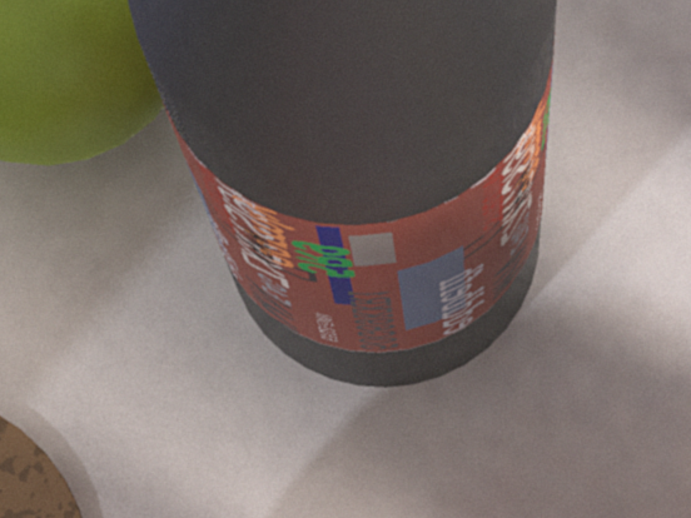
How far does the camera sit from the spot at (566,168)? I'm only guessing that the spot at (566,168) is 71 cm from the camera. 63.6 cm
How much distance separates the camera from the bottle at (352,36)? 41.8 cm
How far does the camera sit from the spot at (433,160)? 45.1 cm
